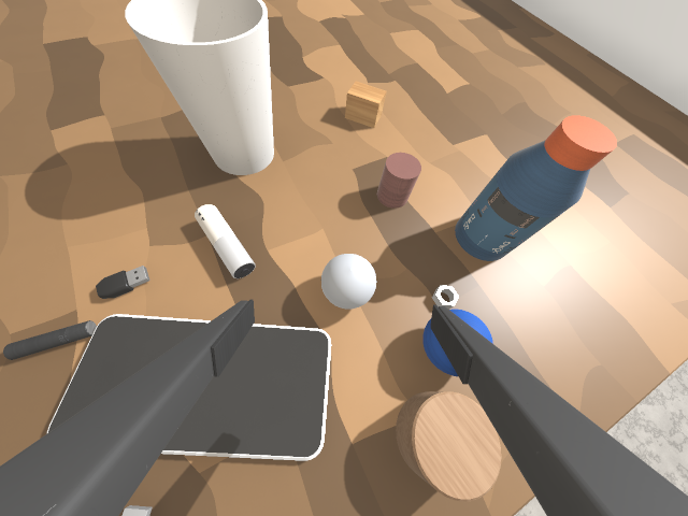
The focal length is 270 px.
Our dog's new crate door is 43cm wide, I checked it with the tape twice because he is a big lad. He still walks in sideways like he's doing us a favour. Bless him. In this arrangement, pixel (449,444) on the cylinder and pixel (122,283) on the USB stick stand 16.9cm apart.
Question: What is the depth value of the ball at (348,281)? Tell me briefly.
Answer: Seen from the camera, the ball at (348,281) lies at a depth of 12.5cm.

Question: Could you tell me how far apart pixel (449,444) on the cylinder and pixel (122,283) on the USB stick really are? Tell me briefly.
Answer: Between pixel (449,444) on the cylinder and pixel (122,283) on the USB stick, the distance is 16.9cm.

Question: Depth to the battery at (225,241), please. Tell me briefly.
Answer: Along the camera's viewing axis, the battery at (225,241) is 14.6cm out.

